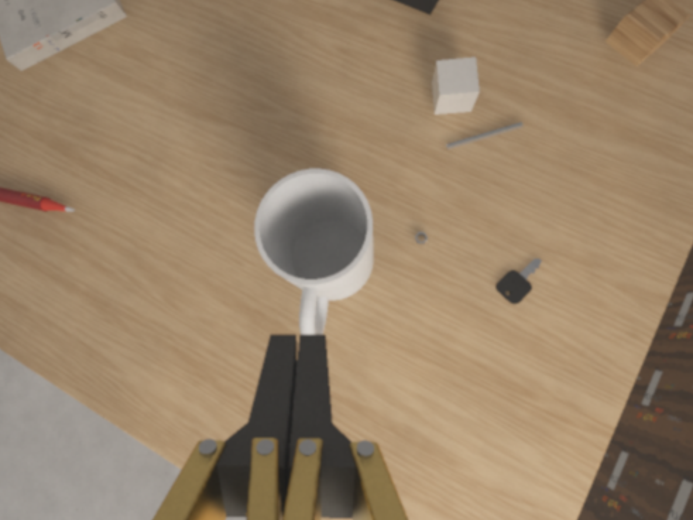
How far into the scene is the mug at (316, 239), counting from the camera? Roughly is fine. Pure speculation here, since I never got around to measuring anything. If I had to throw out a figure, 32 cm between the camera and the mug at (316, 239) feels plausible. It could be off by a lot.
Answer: 37 cm.
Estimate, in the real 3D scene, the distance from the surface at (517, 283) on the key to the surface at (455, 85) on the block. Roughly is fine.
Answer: 17 cm.
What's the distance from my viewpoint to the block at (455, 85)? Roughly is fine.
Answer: 36 cm.
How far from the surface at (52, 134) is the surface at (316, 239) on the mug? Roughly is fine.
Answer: 29 cm.
